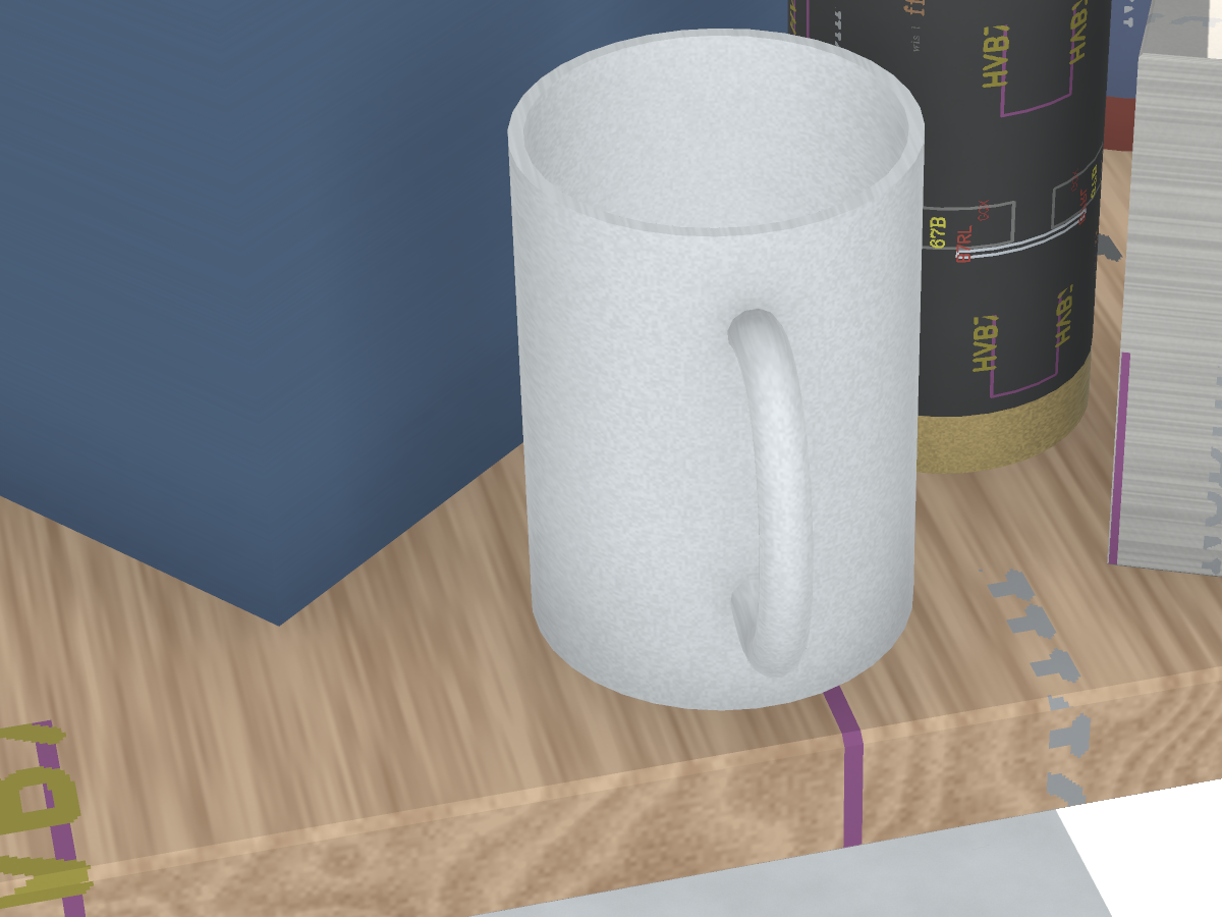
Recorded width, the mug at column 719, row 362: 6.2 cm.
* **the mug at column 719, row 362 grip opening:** 6.2 cm
